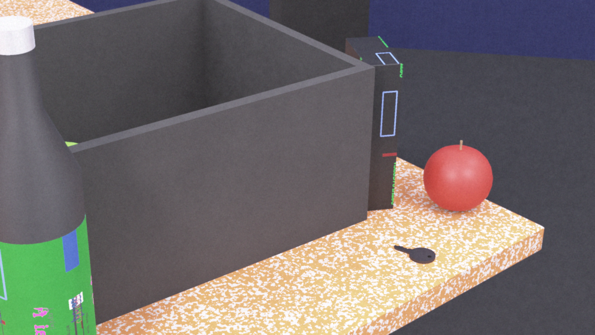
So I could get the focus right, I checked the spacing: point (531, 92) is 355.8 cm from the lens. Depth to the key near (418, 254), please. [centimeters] roughly 106.1 cm
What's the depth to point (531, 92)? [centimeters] 355.8 cm
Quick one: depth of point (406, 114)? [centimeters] roughly 337.8 cm
